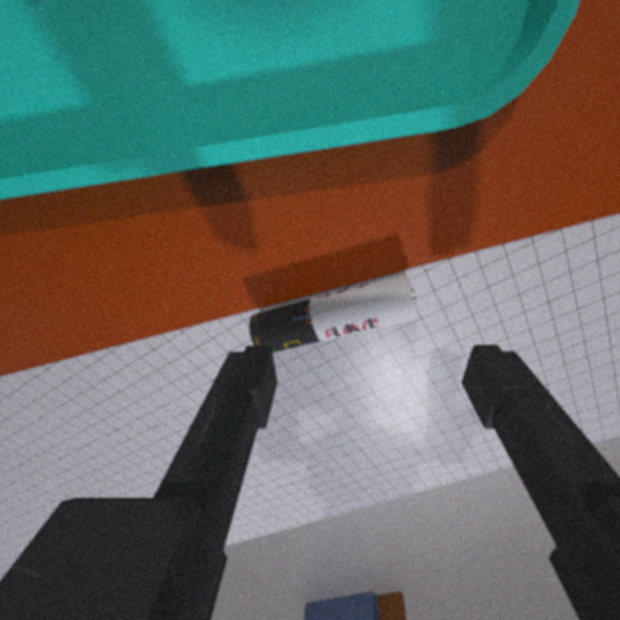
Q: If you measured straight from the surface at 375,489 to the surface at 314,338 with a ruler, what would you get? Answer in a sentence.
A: I get 15.1 centimeters.
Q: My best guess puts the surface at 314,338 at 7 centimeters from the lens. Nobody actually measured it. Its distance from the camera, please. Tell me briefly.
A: Estimated at 11 centimeters.
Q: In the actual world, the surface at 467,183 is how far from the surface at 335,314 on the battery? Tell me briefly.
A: Around 6.5 centimeters.
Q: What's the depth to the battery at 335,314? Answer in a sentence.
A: The camera is 10.4 centimeters from the battery at 335,314.
